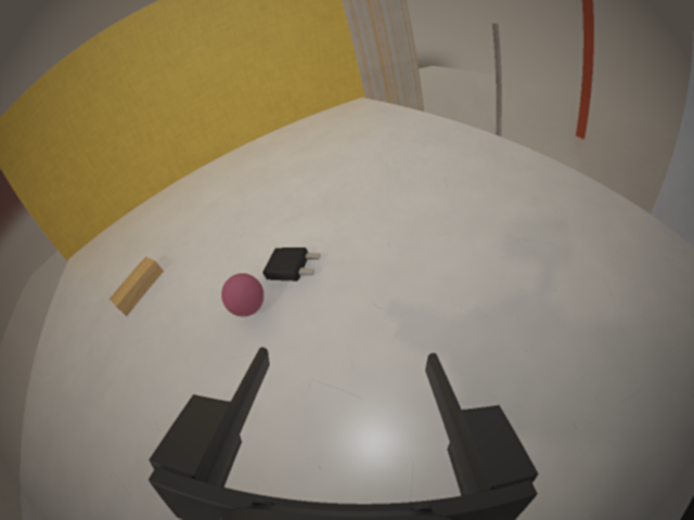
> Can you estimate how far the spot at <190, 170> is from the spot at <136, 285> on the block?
42.3 cm.
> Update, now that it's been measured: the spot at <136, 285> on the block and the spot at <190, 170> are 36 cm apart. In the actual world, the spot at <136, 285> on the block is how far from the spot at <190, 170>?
36 cm.
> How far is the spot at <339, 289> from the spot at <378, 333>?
5.3 cm.
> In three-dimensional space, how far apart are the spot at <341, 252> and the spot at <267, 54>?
50.1 cm.
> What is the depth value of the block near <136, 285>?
28 cm.
